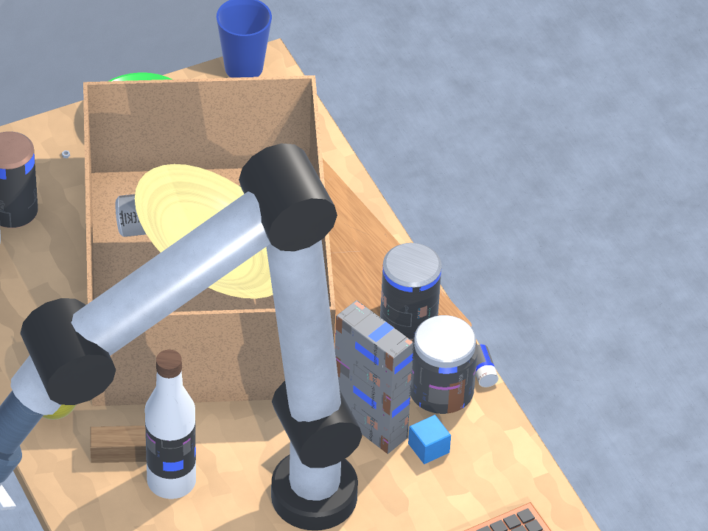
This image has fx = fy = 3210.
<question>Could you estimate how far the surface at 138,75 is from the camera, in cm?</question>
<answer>436 cm</answer>
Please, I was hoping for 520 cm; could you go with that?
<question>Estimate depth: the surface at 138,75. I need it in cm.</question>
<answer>436 cm</answer>
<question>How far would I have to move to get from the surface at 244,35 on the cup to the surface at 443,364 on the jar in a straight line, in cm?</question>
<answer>62 cm</answer>
